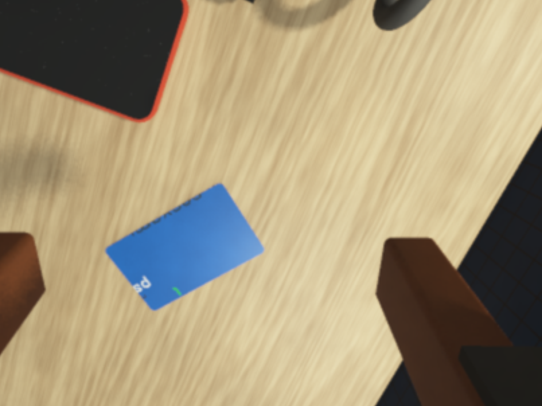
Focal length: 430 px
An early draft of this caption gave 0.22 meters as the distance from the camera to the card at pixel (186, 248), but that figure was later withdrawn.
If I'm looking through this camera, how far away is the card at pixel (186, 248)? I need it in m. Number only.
0.267
